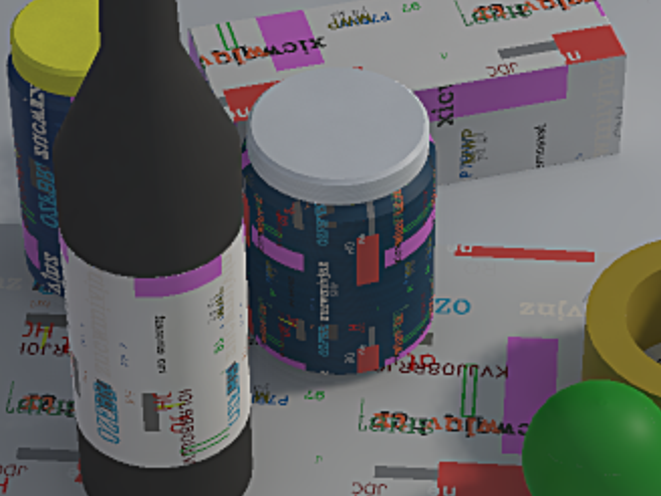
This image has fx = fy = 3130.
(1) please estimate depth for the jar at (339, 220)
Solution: Approximately 4.5 feet.
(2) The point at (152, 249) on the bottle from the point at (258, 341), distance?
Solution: Approximately 0.6 feet.
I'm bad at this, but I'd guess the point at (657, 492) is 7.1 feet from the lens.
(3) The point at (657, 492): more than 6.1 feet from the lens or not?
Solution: No.
